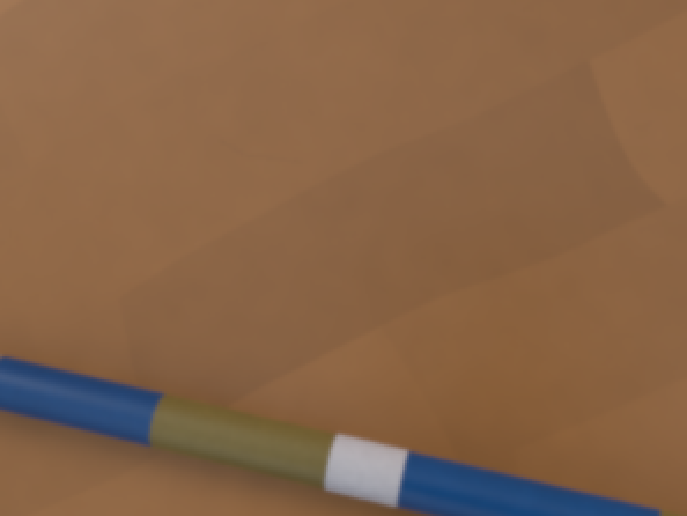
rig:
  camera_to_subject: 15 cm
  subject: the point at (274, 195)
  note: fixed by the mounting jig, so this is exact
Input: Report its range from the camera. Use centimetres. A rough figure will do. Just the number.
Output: 15
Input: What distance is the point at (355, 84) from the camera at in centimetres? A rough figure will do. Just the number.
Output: 15
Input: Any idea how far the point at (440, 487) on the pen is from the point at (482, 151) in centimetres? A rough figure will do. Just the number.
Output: 5
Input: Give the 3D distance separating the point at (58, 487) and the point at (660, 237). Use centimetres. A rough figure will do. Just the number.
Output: 9
